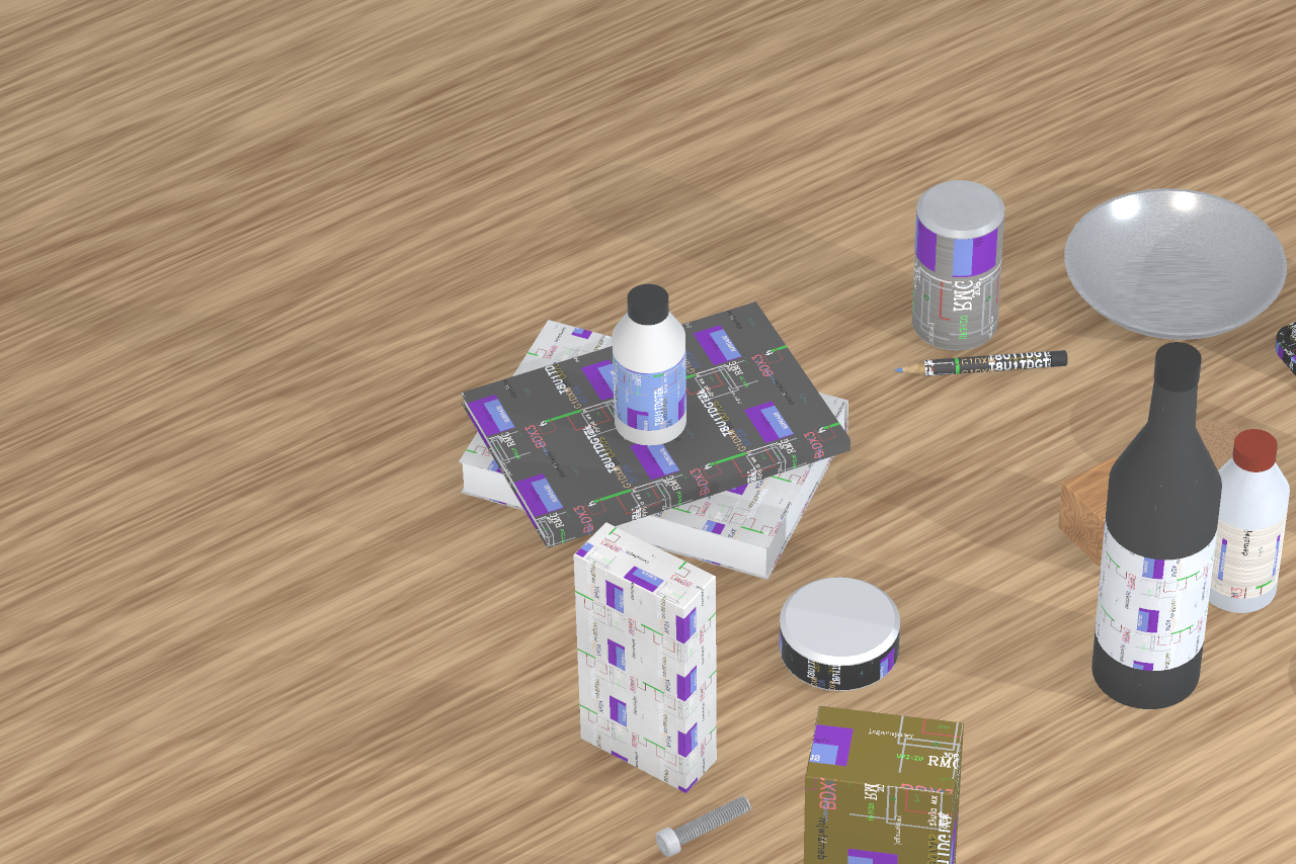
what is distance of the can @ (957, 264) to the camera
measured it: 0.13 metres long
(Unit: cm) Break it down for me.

Real span = 13.0 cm, as given
Opposite edges: (953, 349), (962, 180)
Span in the image = √((962 - 953)² + (349 - 180)²) = 169 px
Focal length ≈ 4010 px
Distance = focal length × real span / span in the image = 4010 × 13.0 / 169 = 308.5 cm
